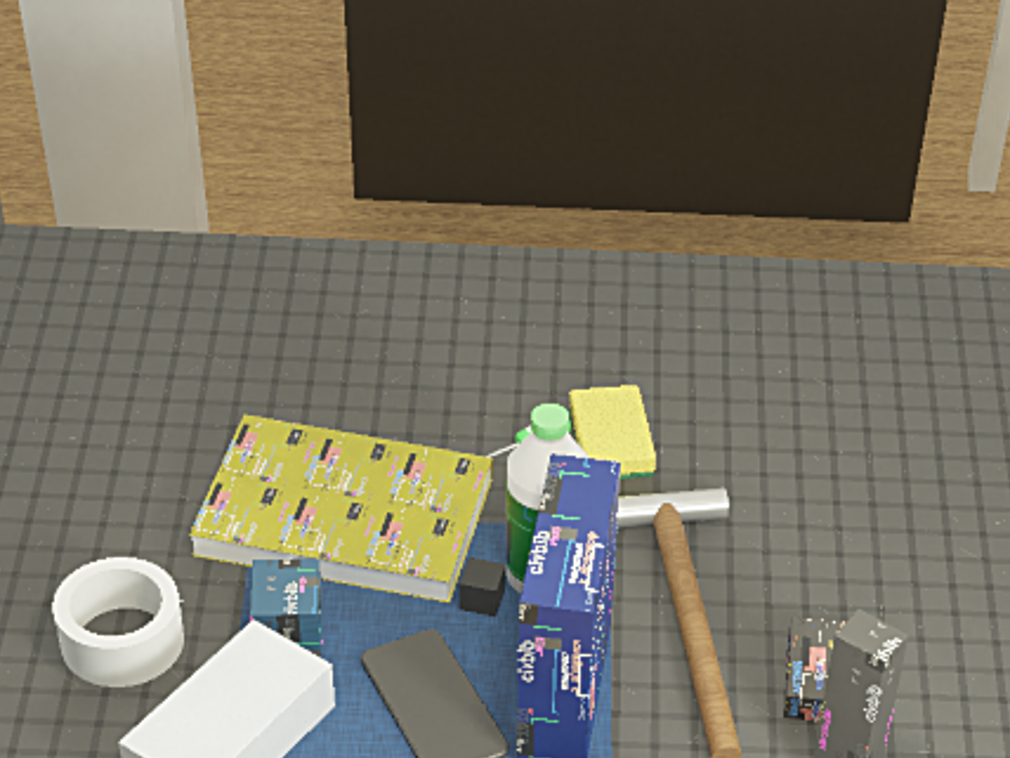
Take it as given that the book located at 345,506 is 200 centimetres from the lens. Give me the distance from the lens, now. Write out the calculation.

Depth = 200.0 cm (given)
No estimate is needed, so the answer is 200.0 cm.
